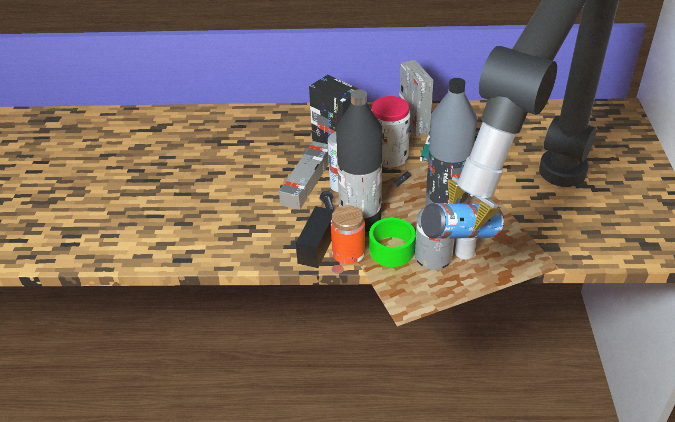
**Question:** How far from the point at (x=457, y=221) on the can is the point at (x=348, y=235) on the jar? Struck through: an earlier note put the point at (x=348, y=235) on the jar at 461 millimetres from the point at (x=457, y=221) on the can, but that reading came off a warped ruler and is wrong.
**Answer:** About 347 millimetres.

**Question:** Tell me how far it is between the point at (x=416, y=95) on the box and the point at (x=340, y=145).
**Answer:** About 368 millimetres.

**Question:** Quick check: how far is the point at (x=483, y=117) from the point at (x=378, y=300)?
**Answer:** About 1367 millimetres.

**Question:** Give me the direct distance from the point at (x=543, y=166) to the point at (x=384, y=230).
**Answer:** About 401 millimetres.

